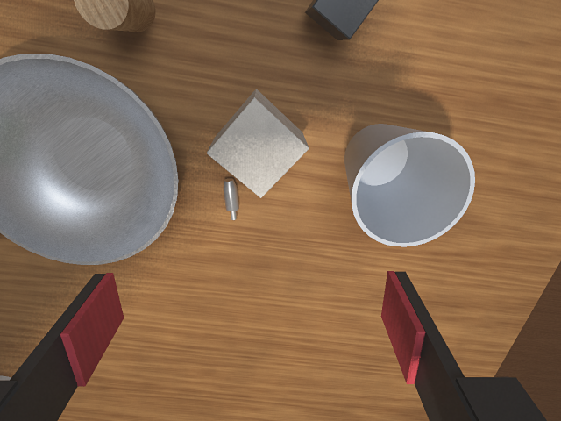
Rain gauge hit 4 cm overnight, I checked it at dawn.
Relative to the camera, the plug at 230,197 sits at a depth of 31 cm.
